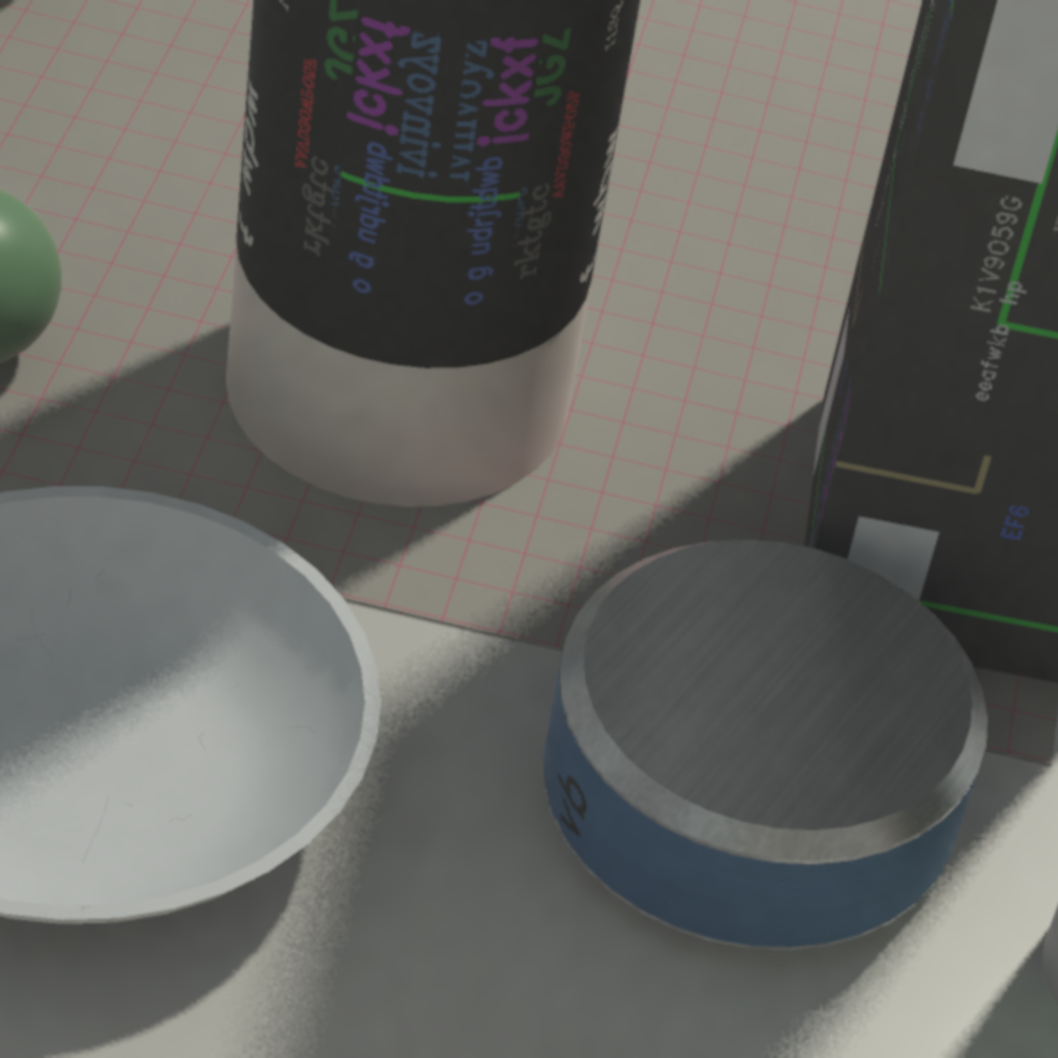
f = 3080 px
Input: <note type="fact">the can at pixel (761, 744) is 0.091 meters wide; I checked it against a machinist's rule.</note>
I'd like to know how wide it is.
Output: 0.091 meters.
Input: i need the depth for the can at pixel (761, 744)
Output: 0.651 meters.
